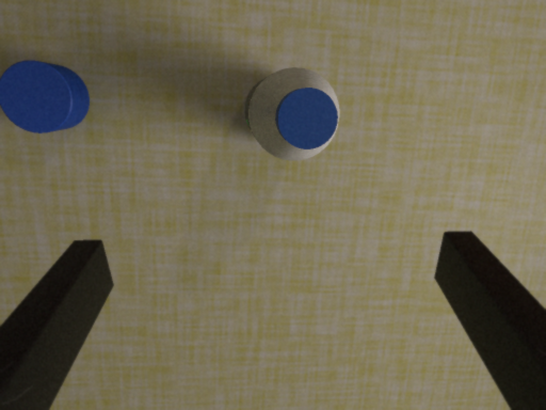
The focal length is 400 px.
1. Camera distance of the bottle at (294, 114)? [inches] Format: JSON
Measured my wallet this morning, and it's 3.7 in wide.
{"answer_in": 7.8}
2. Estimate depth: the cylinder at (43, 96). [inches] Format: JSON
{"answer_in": 11.1}
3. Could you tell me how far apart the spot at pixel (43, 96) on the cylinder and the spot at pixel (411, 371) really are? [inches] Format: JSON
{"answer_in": 16.2}
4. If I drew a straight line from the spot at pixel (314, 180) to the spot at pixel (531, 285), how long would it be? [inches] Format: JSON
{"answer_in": 9.8}
